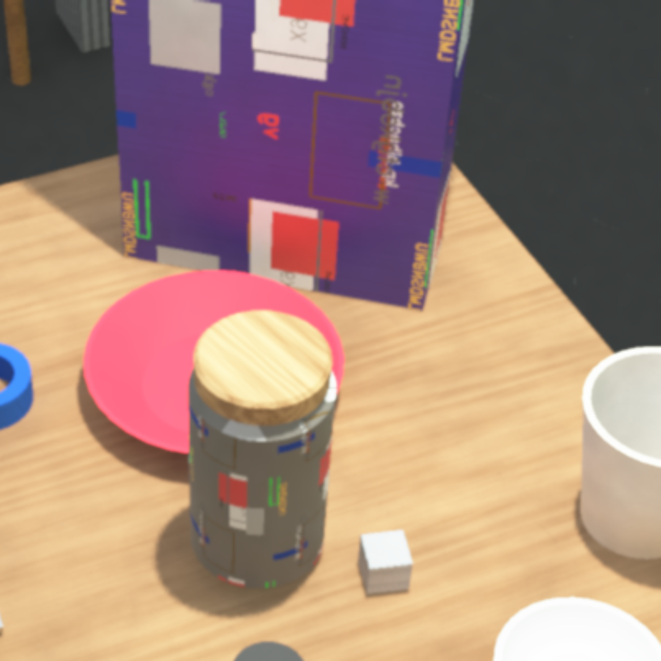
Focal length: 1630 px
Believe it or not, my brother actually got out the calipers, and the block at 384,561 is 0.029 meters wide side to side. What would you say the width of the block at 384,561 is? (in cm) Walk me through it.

True span ≈ 2.9 cm (given)
So the width is 2.9 cm.
